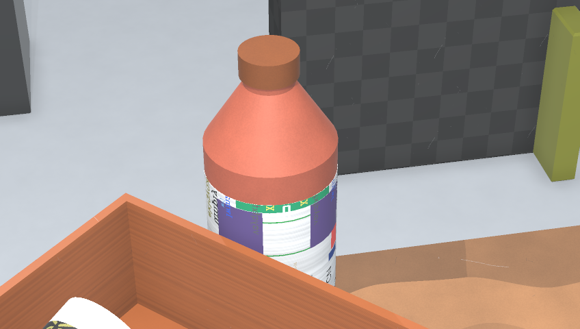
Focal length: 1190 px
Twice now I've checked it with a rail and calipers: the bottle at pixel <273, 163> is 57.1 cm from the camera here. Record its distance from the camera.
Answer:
57.1 cm
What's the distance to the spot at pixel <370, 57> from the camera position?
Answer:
around 201.5 cm
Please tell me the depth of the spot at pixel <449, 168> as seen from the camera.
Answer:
around 216.6 cm
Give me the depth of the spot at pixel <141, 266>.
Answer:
around 64.7 cm
